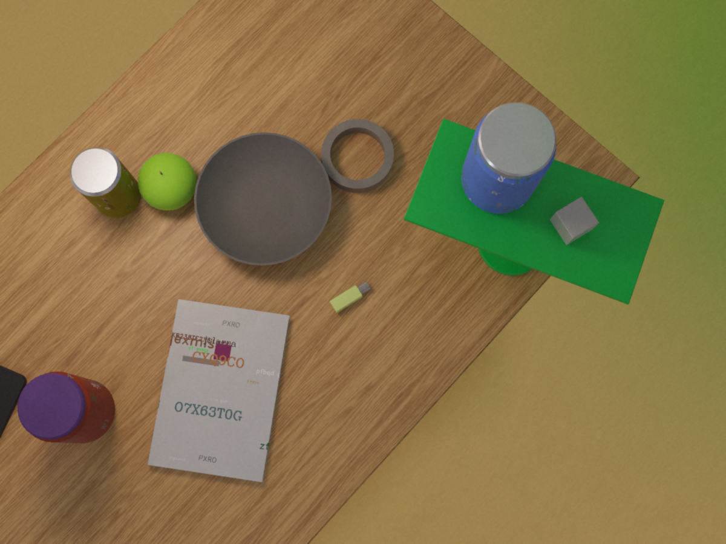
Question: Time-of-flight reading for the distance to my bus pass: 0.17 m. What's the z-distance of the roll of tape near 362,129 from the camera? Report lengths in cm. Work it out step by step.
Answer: Actual span ≈ 10.0 cm
Edge pixels: (321, 156), (393, 156)
Span in the image = 393 − 321 = 72 px
Focal length ≈ 960 px
Depth = focal length × actual span ÷ span in the image = 960 × 10.0 ÷ 72 = 133.3 cm
